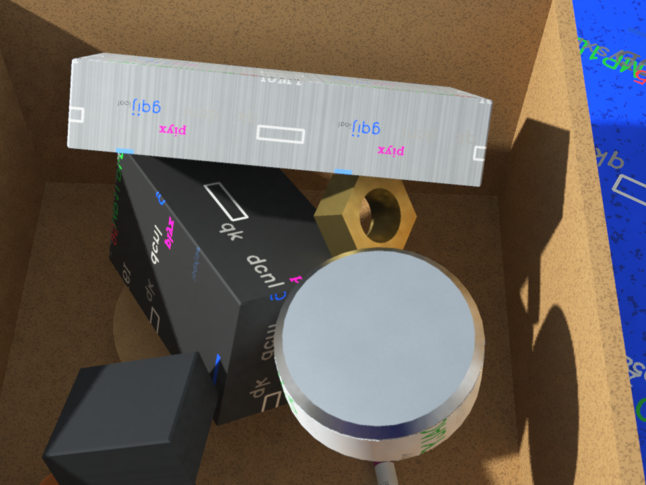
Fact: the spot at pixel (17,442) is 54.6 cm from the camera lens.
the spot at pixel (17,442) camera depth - 54.6 cm
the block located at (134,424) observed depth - 42.4 cm
